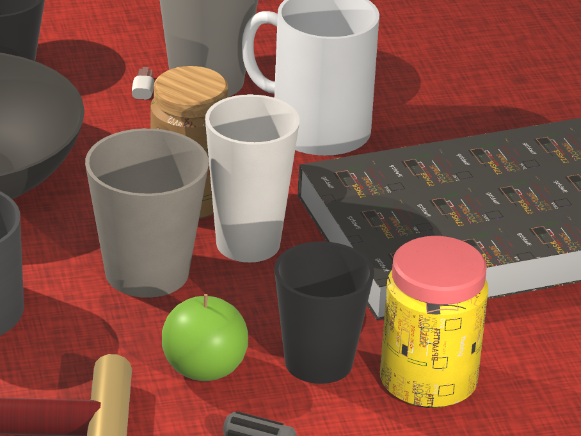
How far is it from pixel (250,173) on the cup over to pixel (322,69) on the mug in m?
roughly 0.17 m
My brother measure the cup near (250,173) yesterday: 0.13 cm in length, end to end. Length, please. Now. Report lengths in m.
I think there's been a mix-up: it looks like 0.13 m, not 0.13 cm.
